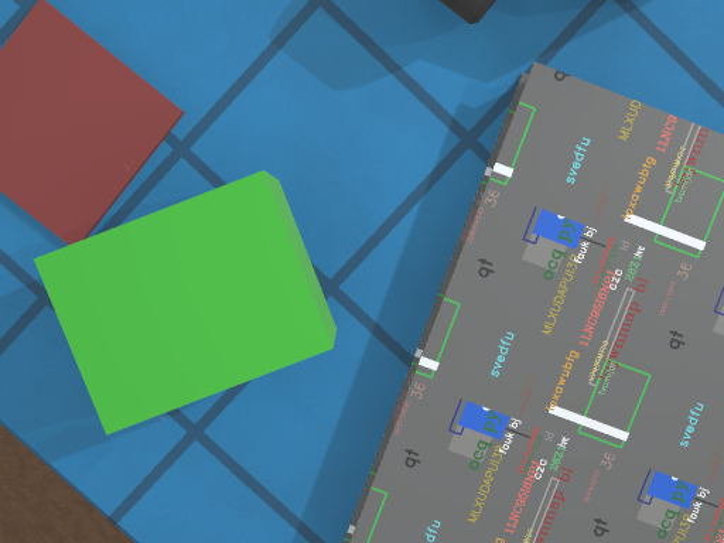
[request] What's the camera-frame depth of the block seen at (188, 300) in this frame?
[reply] approx. 15 centimetres
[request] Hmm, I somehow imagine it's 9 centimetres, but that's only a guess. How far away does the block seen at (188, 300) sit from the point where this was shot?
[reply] approx. 15 centimetres
